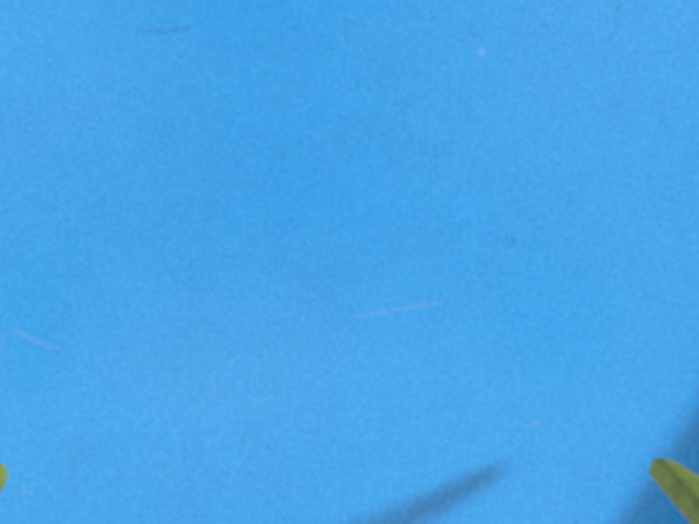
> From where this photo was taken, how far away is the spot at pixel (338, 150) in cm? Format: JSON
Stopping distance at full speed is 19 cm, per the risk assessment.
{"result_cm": 7.5}
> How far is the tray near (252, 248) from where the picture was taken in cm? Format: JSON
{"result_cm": 7.9}
